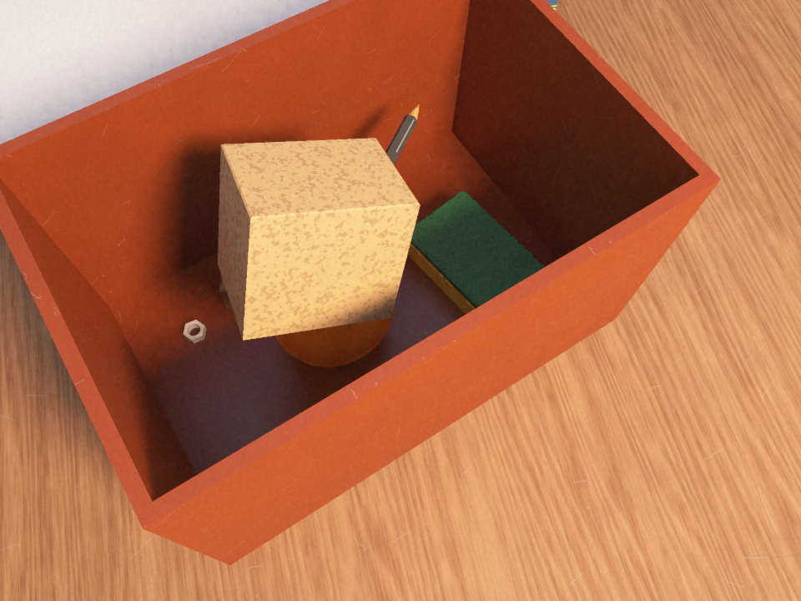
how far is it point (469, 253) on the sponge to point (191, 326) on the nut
About 7.7 inches

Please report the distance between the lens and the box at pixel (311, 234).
About 12.7 inches

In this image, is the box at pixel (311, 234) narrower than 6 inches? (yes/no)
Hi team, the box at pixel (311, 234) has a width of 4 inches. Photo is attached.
Yes

